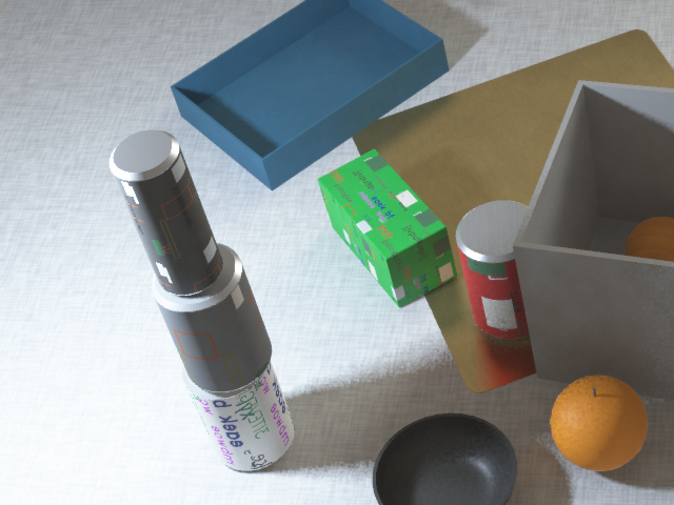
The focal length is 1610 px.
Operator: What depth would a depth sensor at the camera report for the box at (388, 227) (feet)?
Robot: 4.8
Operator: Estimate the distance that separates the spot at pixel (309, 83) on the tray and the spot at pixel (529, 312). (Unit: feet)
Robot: 1.6
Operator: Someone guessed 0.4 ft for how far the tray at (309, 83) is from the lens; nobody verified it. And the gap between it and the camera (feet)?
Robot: 5.7
